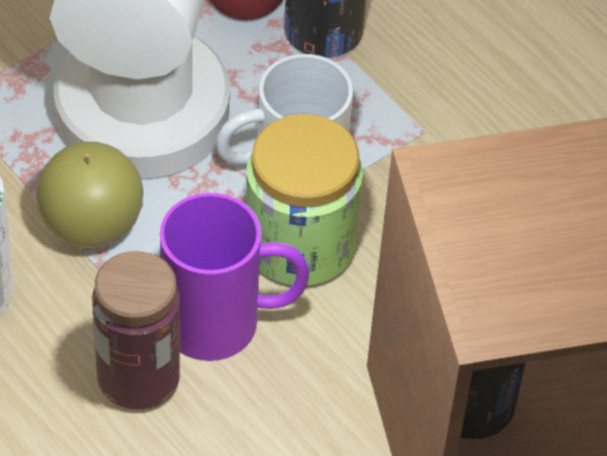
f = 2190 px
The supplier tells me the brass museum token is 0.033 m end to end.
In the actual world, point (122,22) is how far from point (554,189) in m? 0.37 m
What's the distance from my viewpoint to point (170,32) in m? 1.6 m
